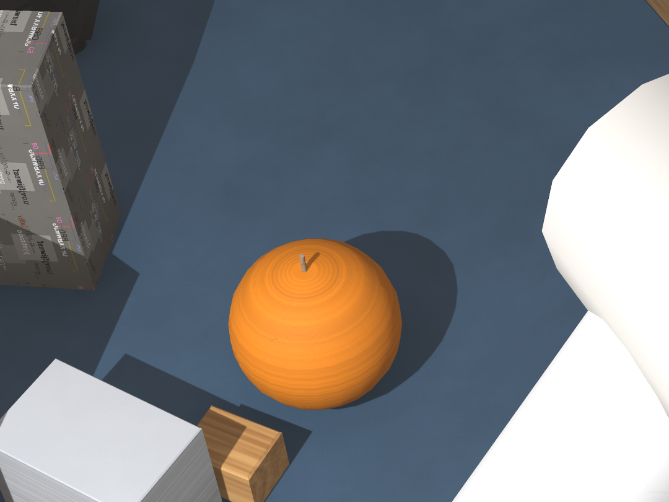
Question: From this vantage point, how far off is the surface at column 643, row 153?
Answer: About 561mm

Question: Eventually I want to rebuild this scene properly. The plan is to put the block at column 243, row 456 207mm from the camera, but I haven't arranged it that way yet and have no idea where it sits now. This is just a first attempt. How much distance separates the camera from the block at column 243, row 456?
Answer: About 933mm

